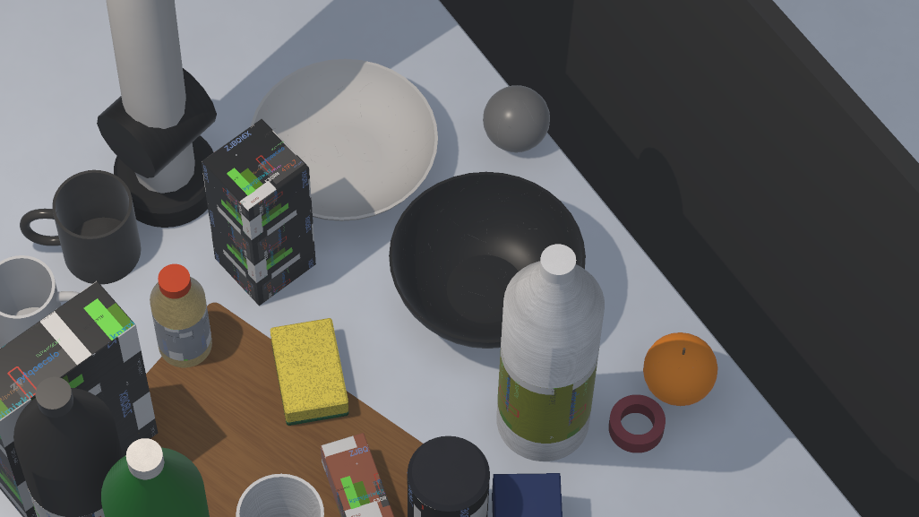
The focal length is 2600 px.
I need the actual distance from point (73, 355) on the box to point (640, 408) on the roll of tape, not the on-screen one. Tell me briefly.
Roughly 0.56m.
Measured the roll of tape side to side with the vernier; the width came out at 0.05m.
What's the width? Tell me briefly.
0.05m wide.
